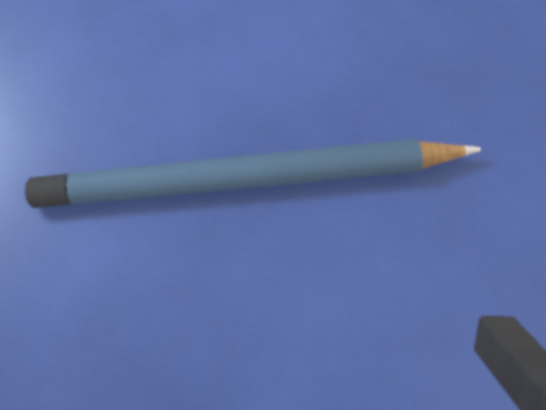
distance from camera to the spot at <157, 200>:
21.3 cm
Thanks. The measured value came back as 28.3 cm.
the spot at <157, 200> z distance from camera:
28.3 cm
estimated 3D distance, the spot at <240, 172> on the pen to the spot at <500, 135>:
11.3 cm
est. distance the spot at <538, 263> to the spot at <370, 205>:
6.7 cm
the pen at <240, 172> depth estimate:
27.3 cm
